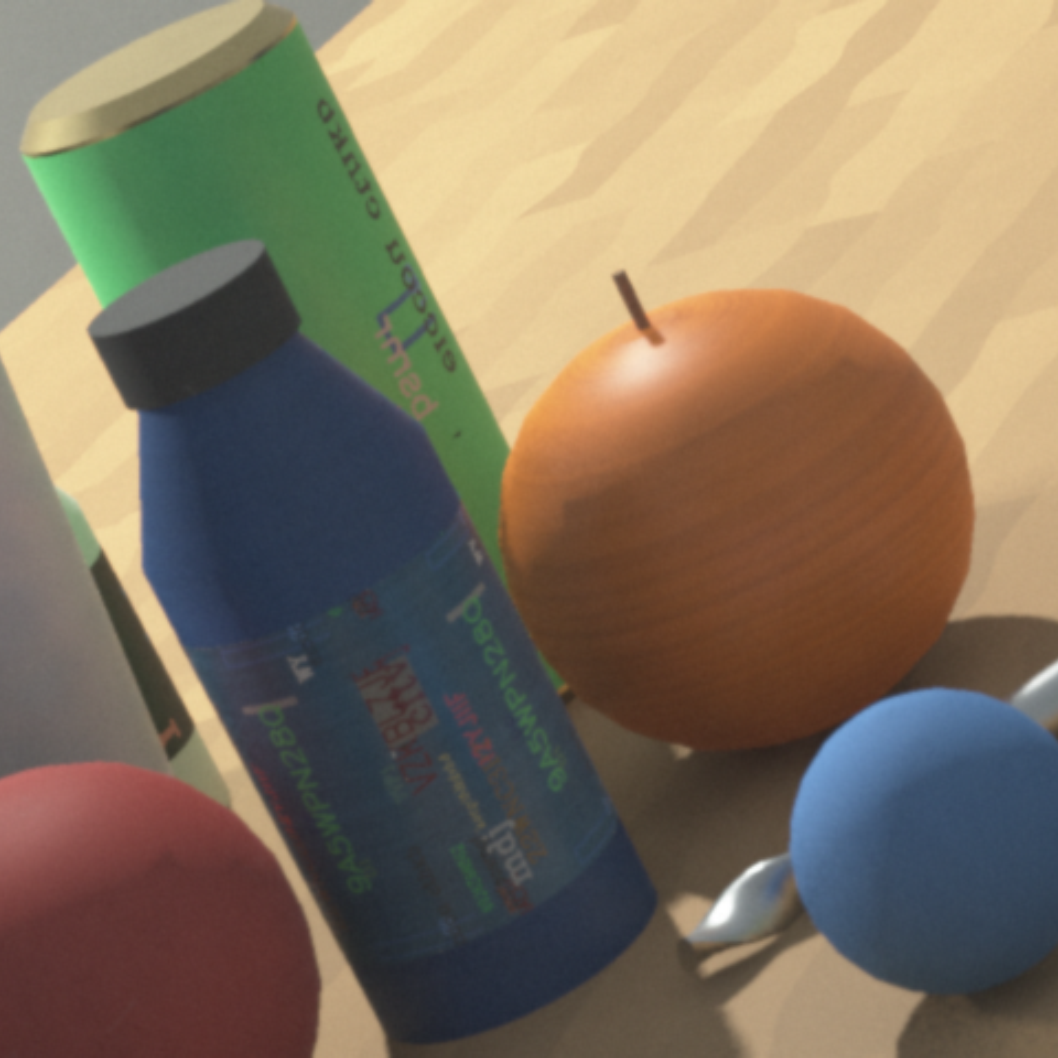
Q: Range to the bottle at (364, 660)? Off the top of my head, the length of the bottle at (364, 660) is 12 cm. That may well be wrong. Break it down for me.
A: Actual span ~ 12.7 cm
Edges: (168, 268), (538, 1008)
Apparent span = sqrt((538 - 168)**2 + (1008 - 268)**2) = 827 px
Focal length ~ 5160 px
Distance = focal length * actual span / apparent span = 5160 * 12.7 / 827 = 79.2 cm
